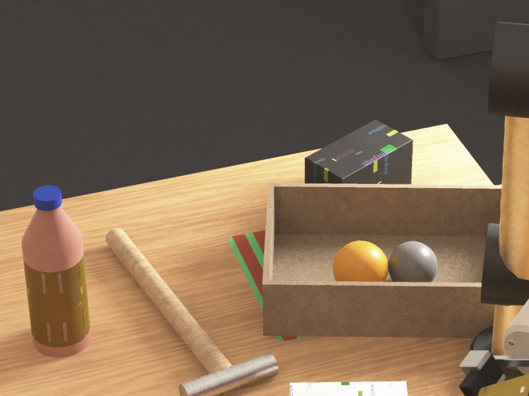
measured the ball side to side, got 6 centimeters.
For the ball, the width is 6 centimeters.
